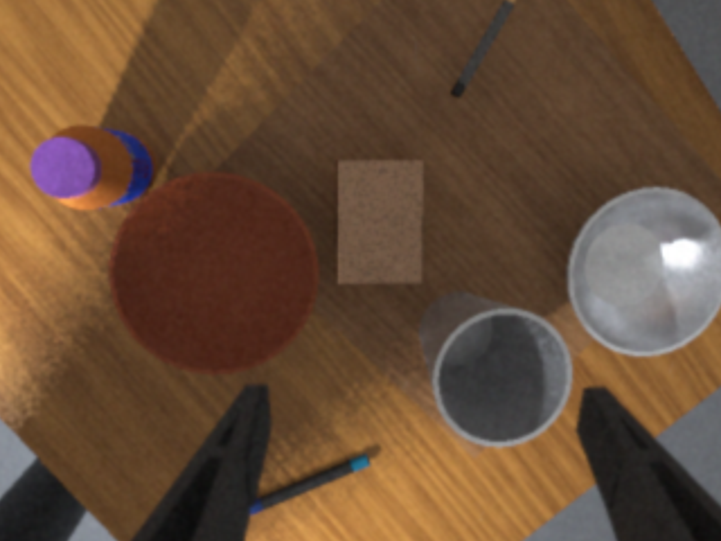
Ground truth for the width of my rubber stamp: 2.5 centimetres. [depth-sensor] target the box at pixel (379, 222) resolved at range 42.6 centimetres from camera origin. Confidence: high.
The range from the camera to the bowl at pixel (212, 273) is 44.5 centimetres.
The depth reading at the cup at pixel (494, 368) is 44.6 centimetres.
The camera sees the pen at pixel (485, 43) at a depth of 43.3 centimetres.
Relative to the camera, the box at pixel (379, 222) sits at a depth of 42.6 centimetres.
